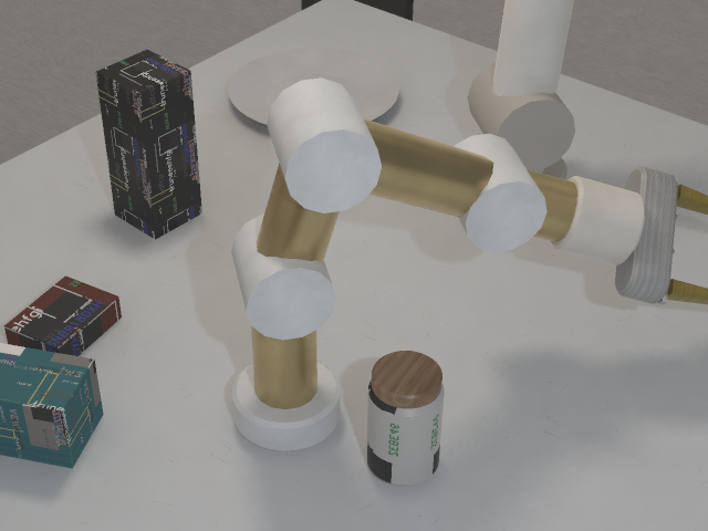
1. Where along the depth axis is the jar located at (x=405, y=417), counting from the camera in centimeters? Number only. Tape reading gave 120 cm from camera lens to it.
120
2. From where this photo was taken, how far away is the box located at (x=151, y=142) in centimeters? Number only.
153
